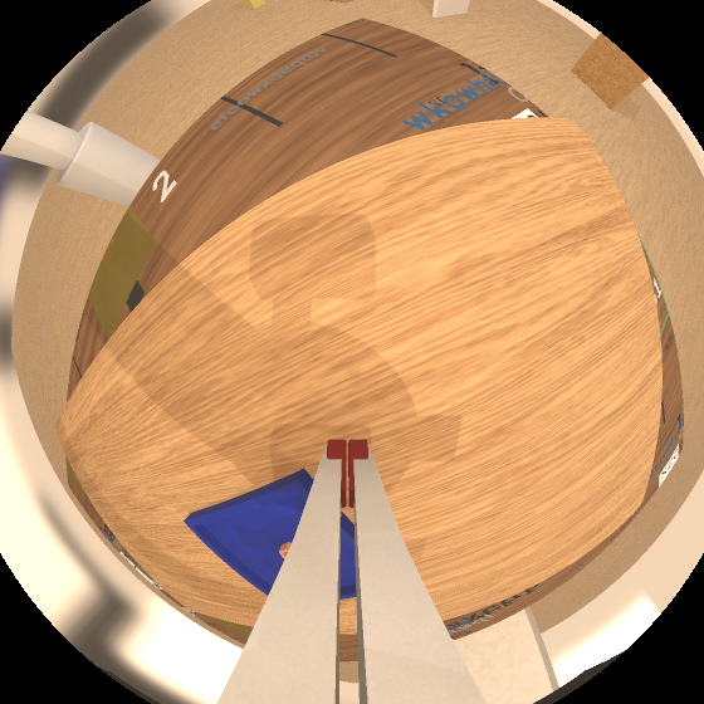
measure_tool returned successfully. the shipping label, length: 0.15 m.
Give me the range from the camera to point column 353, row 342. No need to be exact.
Estimated at 0.11 m.
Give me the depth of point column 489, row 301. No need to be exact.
It's about 0.1 m away.
